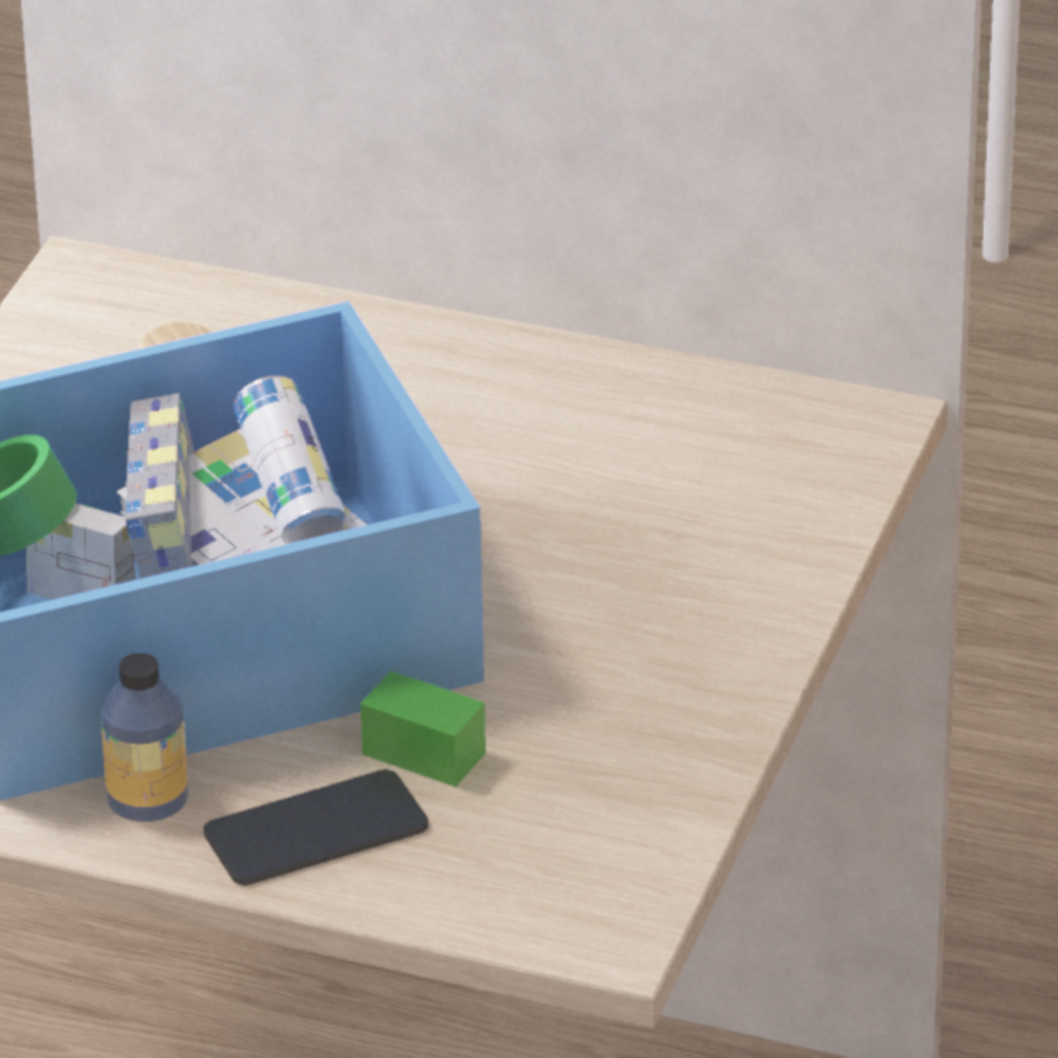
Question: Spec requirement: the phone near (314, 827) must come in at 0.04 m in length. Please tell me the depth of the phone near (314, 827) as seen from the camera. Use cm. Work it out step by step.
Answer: True span ≈ 16.0 cm
Opposite edges: (217, 856), (413, 798)
Apparent span = √((413 − 217)² + (856 − 798)²) = 204 px
Focal length ≈ 5690 px
Depth = focal length × true span ÷ apparent span = 5690 × 16.0 ÷ 204 = 446.3 cm
